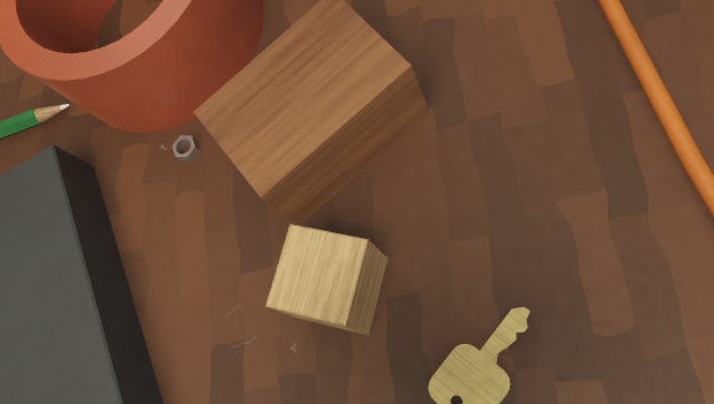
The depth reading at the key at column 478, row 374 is 0.207 m.
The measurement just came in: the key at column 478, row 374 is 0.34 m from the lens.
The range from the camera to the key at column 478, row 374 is 0.34 m.
